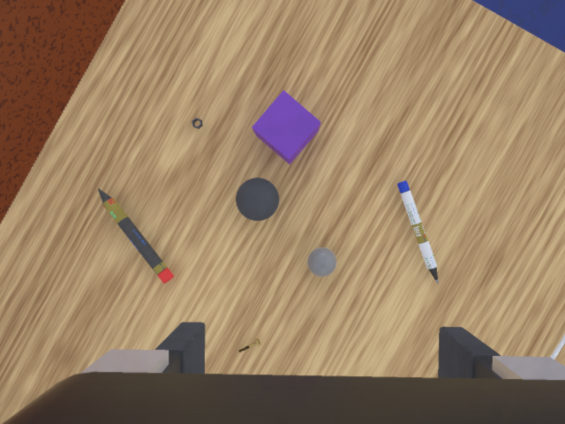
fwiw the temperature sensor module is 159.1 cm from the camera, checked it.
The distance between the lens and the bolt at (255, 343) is 43.3 cm.
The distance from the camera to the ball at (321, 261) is 40.6 cm.
